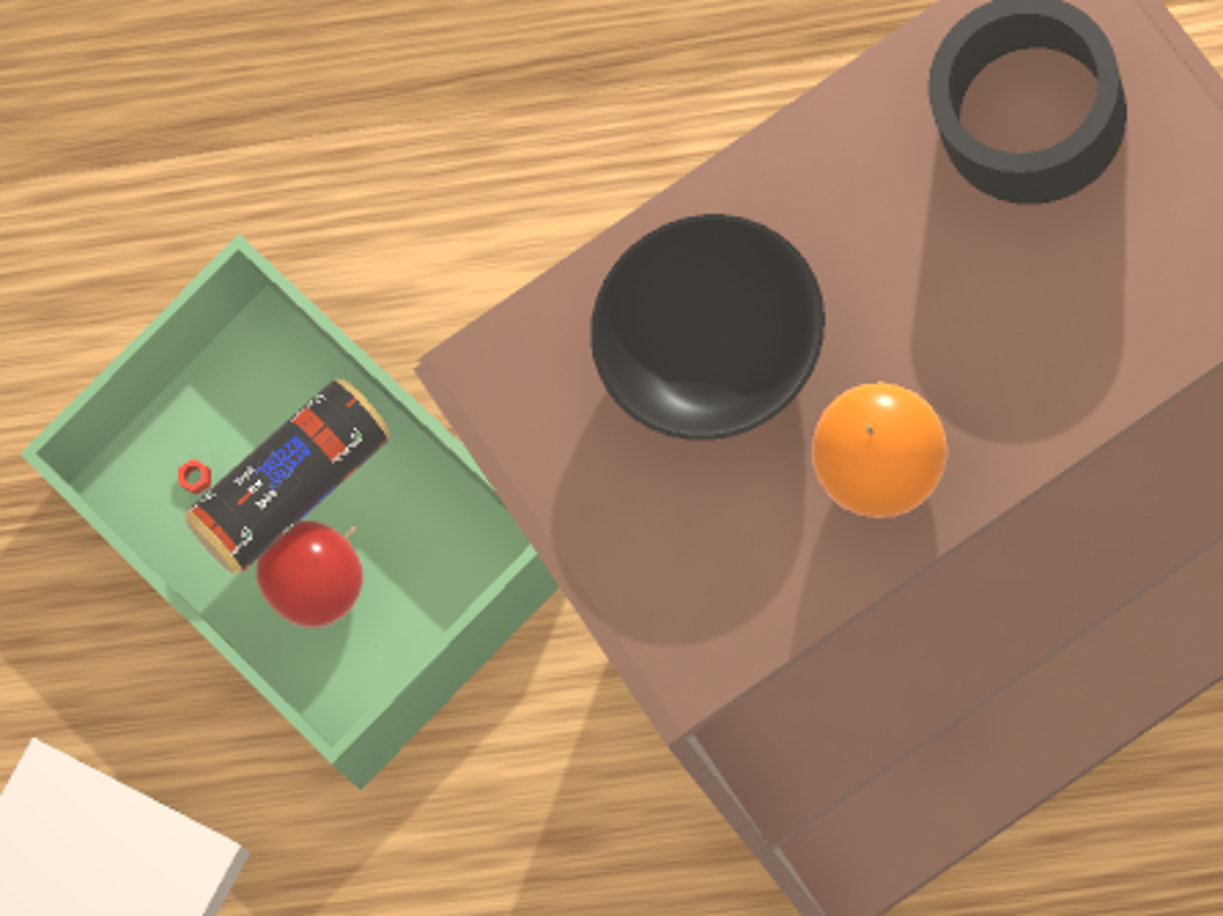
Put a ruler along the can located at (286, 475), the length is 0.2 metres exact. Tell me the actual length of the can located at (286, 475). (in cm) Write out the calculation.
True span ≈ 20.0 cm (given)
There's nothing to calculate: the length is 20.0 cm.
